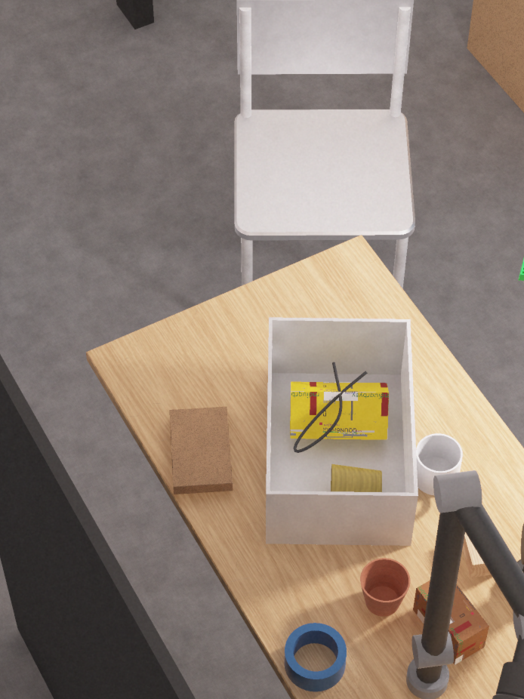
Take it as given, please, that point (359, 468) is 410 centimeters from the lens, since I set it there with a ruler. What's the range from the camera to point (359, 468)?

410 centimeters.

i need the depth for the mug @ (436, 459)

421 centimeters.

